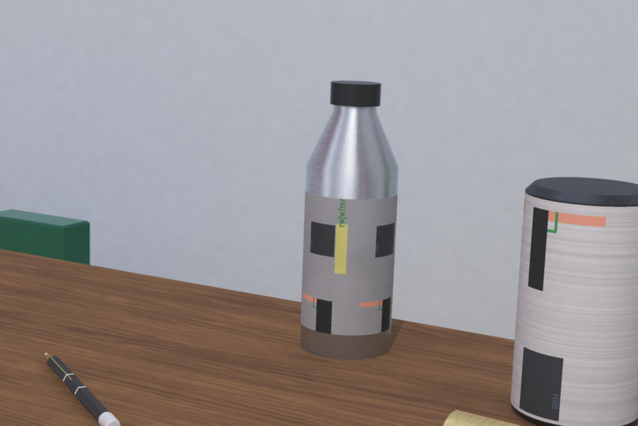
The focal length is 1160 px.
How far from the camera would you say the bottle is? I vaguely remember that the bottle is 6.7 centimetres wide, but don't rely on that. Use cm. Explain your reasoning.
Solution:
True span: about 5.5 cm
Edge pixels: (304, 218), (395, 222)
Span in pixels = sqrt((395 - 304)^2 + (222 - 218)^2) = 91 px
Depth = focal length * true span / span in pixels = 1160 * 5.5 / 91 = 70.1 cm
